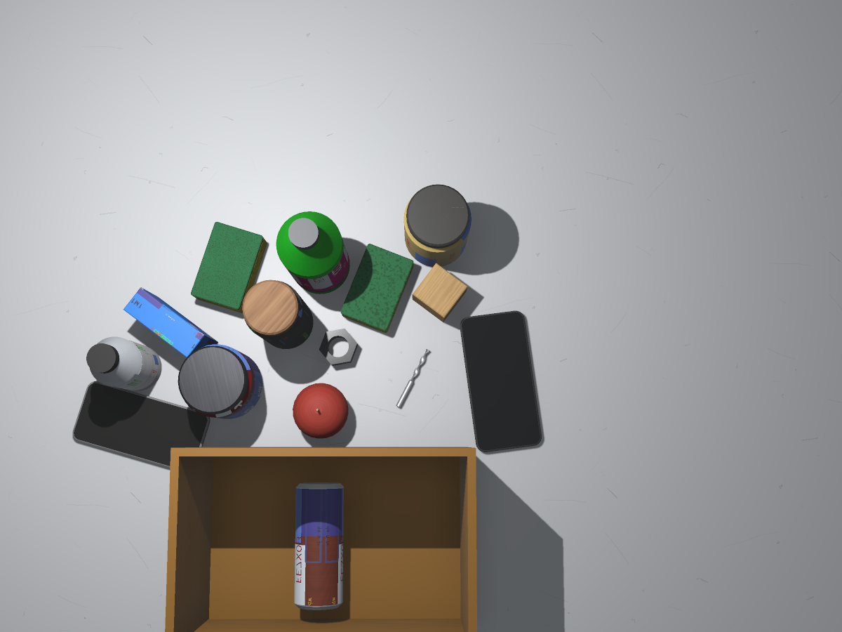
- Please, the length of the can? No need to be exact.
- 13 cm.
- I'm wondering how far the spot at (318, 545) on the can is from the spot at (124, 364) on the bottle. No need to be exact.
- 28 cm.
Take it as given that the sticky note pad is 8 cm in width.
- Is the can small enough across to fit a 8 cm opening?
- Yes.
